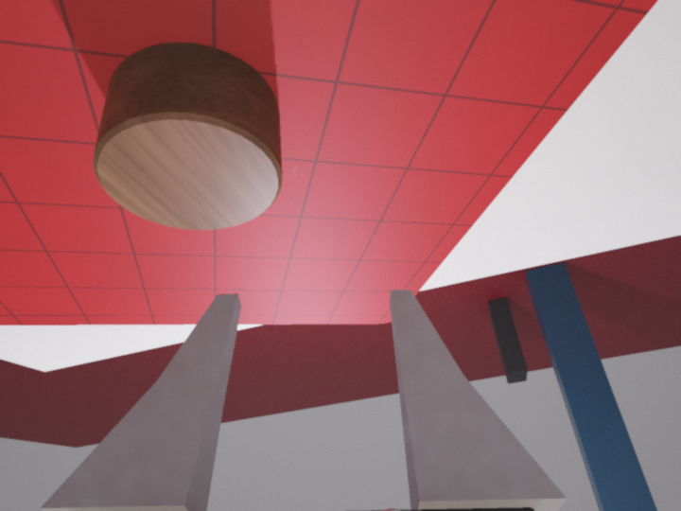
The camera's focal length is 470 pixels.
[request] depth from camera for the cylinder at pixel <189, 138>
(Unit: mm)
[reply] 125 millimeters.
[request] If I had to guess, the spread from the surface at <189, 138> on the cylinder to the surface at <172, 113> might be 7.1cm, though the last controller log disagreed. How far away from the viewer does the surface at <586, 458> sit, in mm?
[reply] 1972 millimeters.
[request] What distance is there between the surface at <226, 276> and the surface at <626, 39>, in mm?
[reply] 203 millimeters.
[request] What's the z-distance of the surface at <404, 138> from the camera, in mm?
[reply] 176 millimeters.
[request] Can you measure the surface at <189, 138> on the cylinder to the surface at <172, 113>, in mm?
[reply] 8 millimeters.
